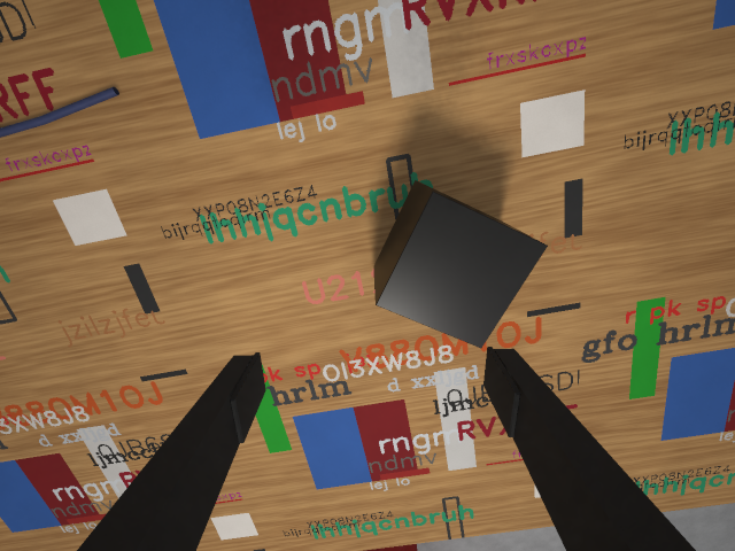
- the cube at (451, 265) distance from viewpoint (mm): 153
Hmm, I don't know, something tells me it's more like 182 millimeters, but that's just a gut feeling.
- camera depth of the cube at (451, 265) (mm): 153
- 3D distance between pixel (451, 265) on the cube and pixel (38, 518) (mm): 398
